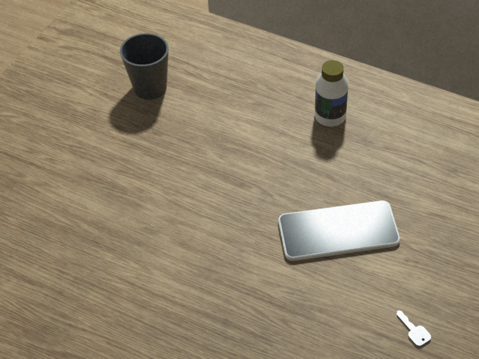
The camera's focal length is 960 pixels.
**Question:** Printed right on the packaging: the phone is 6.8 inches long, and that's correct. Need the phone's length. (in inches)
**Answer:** 6.8 inches

